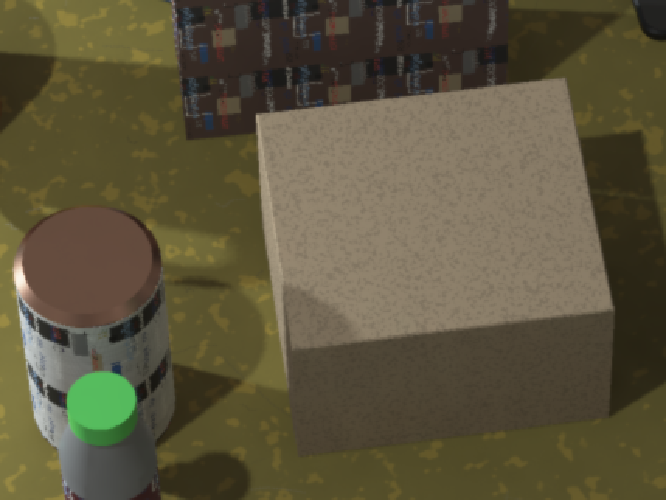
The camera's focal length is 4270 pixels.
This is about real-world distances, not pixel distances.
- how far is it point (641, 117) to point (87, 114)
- 0.27 metres
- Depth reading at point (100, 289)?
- 1.89 metres
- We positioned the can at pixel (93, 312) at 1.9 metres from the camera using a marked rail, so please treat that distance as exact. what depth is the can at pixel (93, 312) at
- 1.9 metres
